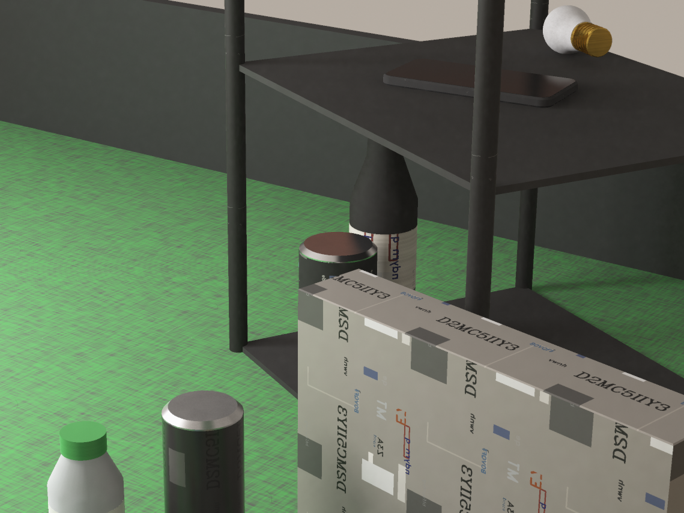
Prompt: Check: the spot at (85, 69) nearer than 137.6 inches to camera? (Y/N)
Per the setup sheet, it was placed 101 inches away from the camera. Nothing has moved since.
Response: Y

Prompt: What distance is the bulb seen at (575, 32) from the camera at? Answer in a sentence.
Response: The camera is 67.7 inches from the bulb seen at (575, 32).

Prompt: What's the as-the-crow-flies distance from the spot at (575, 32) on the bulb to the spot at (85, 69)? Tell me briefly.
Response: 42.6 inches

